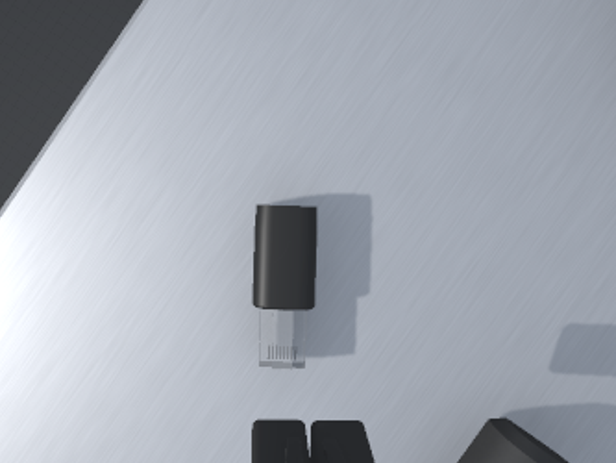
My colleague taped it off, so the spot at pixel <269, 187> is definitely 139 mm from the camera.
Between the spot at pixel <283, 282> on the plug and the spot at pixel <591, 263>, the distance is 66 mm.
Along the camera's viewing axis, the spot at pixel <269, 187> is 139 mm out.
